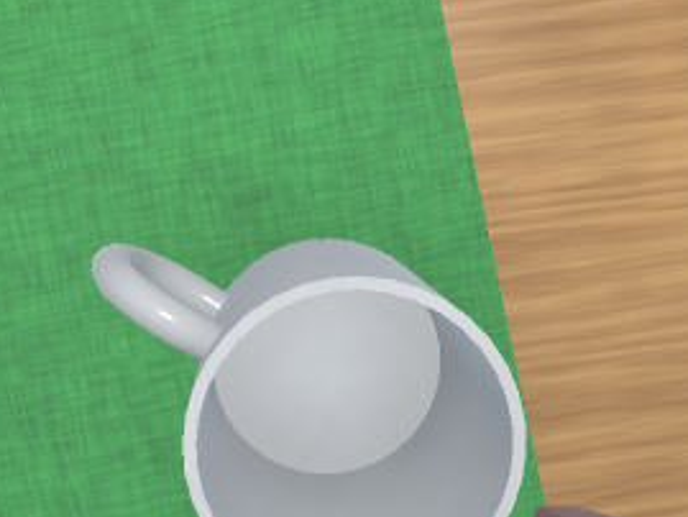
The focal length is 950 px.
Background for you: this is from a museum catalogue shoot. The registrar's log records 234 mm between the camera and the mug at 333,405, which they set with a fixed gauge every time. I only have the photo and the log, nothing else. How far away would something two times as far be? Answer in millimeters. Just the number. 468
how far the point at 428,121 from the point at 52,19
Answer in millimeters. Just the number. 94
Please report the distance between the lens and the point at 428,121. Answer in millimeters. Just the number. 231
